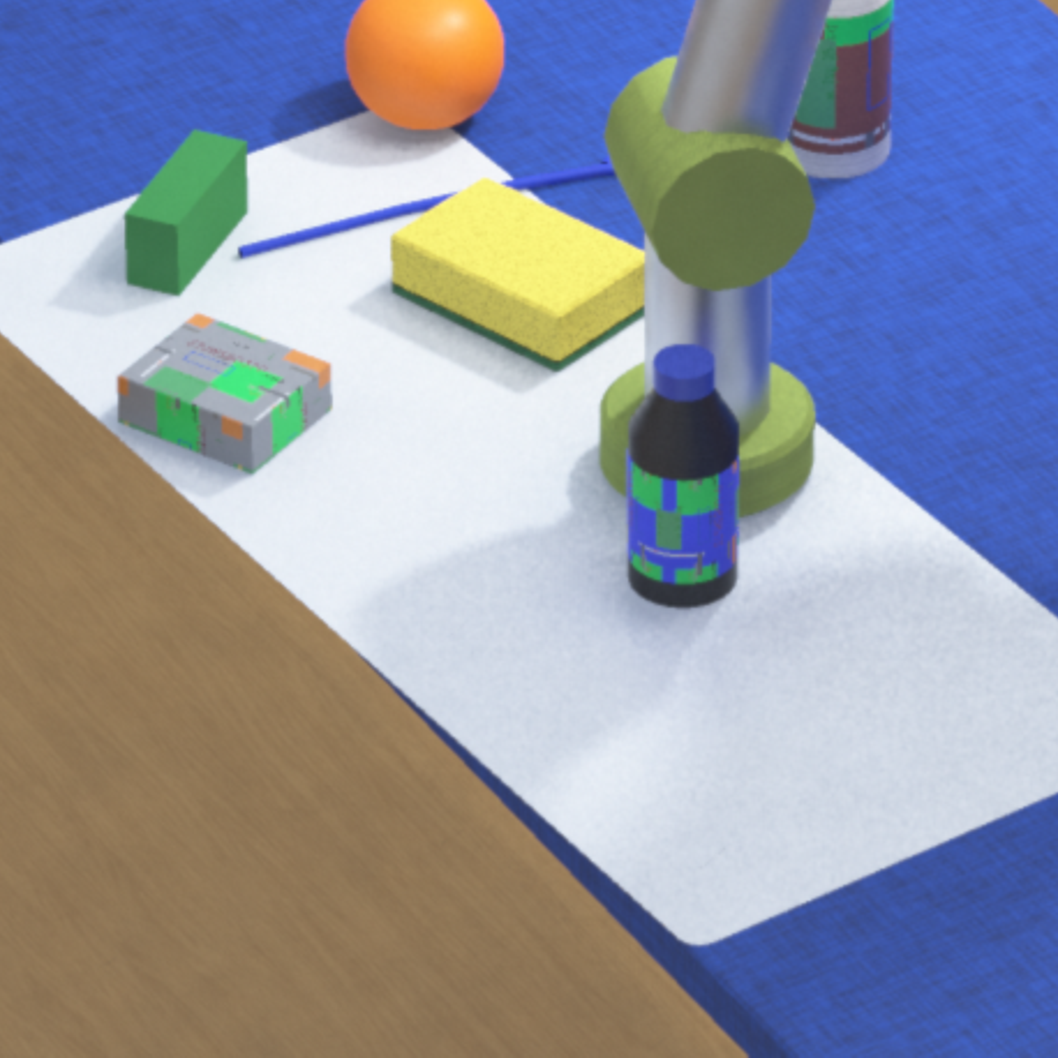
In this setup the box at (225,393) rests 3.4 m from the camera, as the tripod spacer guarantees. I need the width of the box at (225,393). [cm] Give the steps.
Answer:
Distance from the camera ~ 340.0 cm (as stated)
Edges: (140, 360), (310, 426)
Apparent size = sqrt((310 - 140)**2 + (426 - 360)**2) = 182 px
Focal length ~ 8290 px
Actual size = distance from the camera * apparent size / focal length = 340.0 * 182 / 8290 = 7.5 cm
